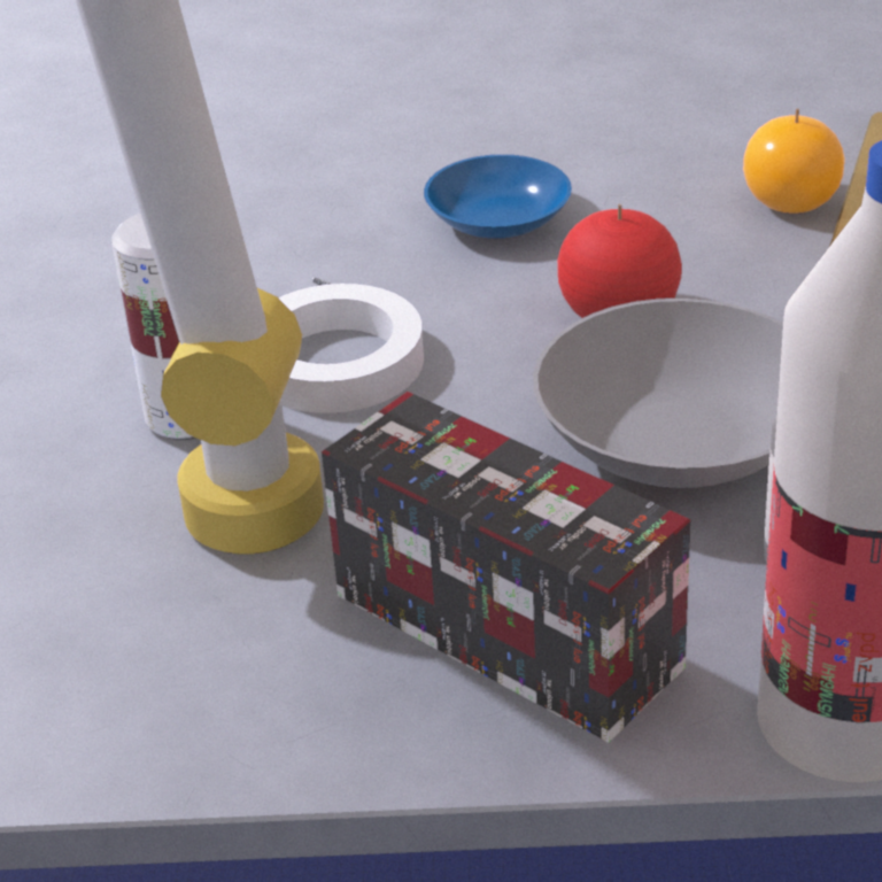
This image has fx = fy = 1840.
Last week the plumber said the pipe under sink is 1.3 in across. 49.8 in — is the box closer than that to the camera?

yes

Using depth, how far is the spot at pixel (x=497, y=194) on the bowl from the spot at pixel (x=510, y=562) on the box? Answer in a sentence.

A straight line from the spot at pixel (x=497, y=194) on the bowl to the spot at pixel (x=510, y=562) on the box would be 20.3 in long.

